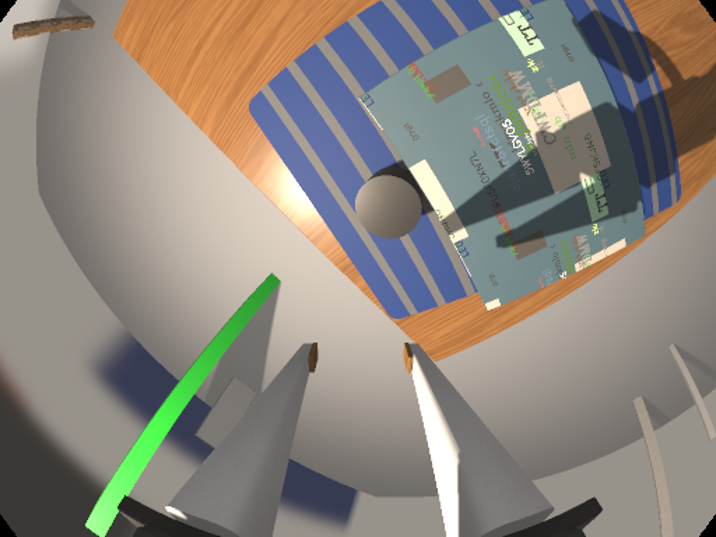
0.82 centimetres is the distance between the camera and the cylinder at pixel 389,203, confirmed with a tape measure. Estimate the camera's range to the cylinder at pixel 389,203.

It looks closer to 20.4 centimetres, so I'd double-check that 0.82 centimetres.

